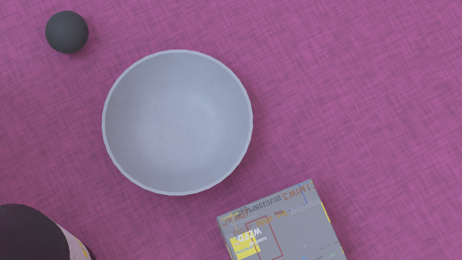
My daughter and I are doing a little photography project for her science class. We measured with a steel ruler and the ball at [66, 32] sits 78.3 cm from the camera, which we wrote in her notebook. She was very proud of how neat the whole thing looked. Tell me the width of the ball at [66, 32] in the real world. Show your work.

Distance ≈ 78.3 cm, as given
Edges: (45, 32), (88, 32)
Size in the image = 88 − 45 = 43 px
Focal length ≈ 860 px
True size = distance × size in the image ÷ focal length = 78.3 × 43 ÷ 860 = 3.9 cm
